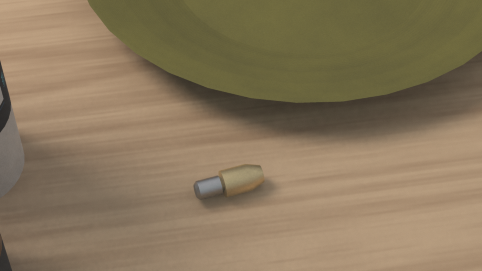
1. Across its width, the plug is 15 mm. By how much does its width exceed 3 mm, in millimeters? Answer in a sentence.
That would be 12 mm.
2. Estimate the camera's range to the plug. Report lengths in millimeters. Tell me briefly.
568 mm.
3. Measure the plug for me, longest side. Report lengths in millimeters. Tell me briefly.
38 mm end to end.
